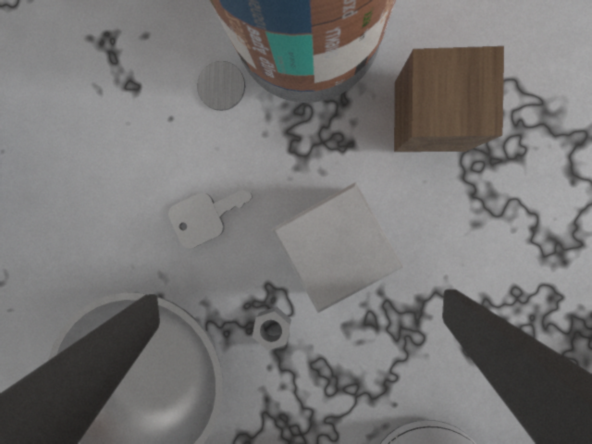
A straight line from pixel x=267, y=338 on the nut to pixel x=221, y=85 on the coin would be 12.2 cm long.
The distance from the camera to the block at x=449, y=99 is 12.8 cm.
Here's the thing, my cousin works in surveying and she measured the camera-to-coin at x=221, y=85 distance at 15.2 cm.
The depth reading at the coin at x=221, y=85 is 15.2 cm.
